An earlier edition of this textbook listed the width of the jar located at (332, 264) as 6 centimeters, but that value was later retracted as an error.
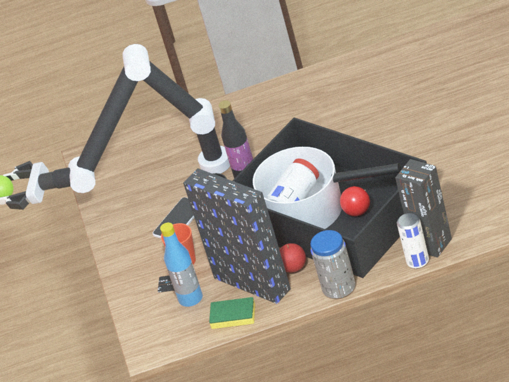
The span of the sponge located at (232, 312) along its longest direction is 11 centimeters.
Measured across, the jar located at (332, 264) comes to 8 centimeters.
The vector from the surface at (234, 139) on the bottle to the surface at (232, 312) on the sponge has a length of 49 centimeters.
